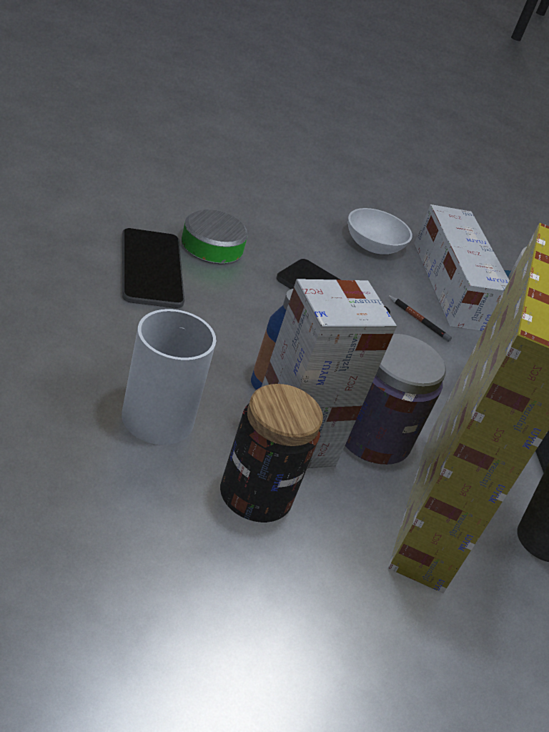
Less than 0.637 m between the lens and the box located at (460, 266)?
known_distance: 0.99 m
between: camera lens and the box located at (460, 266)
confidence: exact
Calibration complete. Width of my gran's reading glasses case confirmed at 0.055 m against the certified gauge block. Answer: No.
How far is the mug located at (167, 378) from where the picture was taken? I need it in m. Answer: 0.69
